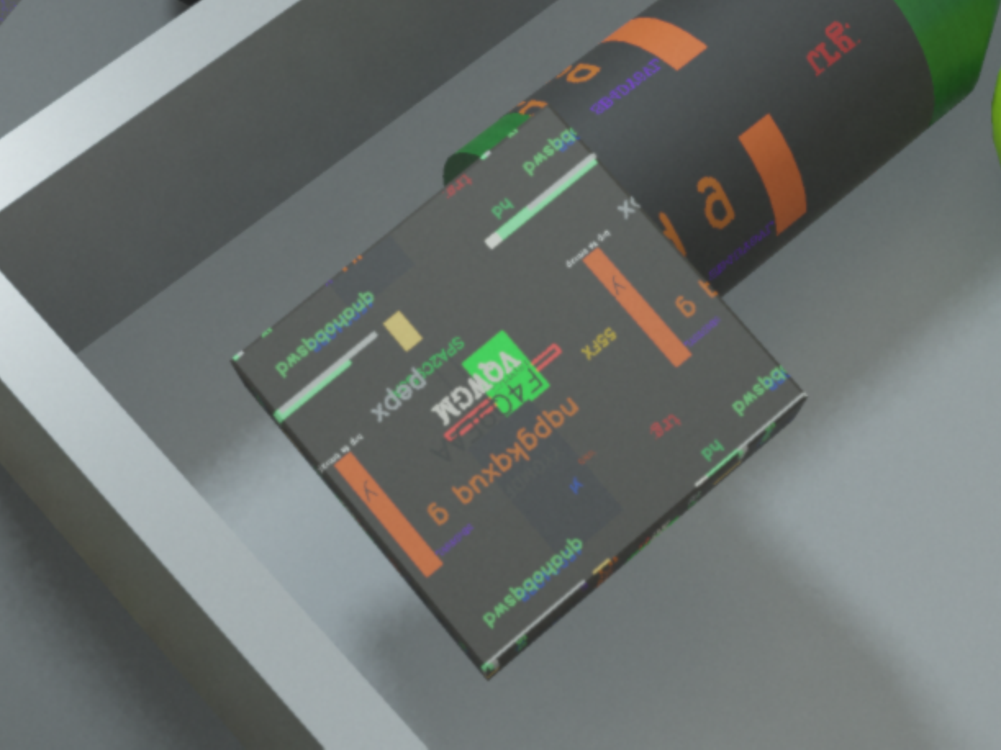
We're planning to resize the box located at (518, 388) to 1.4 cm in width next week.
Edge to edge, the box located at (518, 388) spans 8.1 cm.
